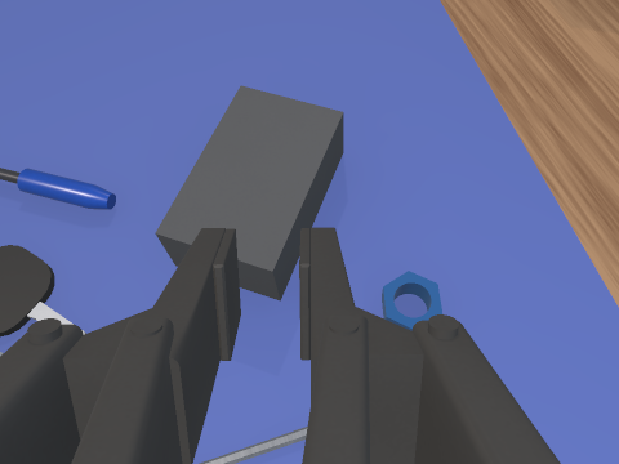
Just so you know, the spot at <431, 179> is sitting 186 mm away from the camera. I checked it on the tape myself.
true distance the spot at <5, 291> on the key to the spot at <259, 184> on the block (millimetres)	85
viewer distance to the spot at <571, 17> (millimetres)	221
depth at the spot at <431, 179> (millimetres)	186
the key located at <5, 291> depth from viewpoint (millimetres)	171
